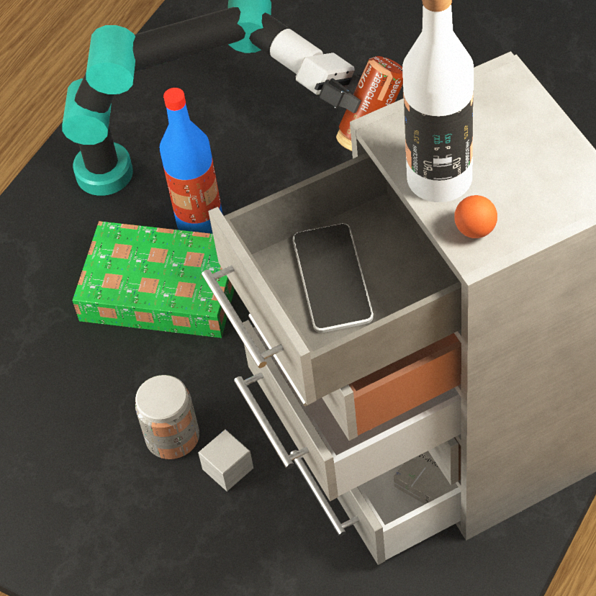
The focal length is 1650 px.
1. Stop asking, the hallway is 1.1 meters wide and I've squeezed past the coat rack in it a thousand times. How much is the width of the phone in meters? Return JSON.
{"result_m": 0.07}
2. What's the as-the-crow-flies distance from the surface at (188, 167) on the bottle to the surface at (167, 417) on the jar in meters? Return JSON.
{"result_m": 0.41}
